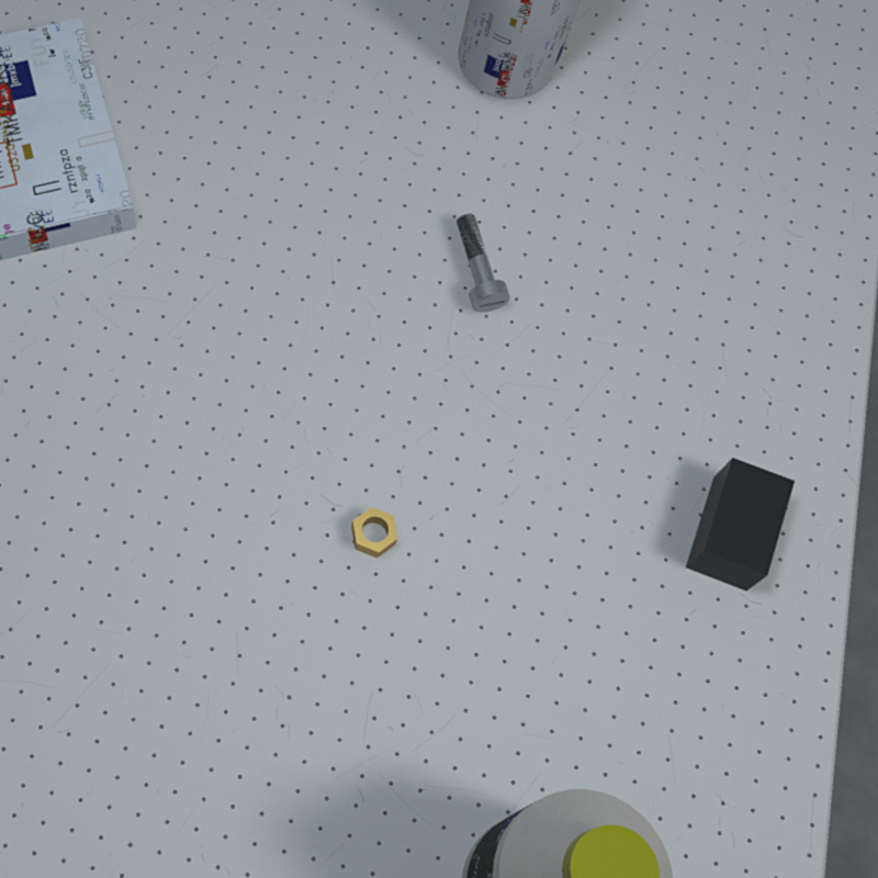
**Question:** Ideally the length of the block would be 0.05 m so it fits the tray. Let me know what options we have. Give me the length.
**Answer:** approx. 0.054 m

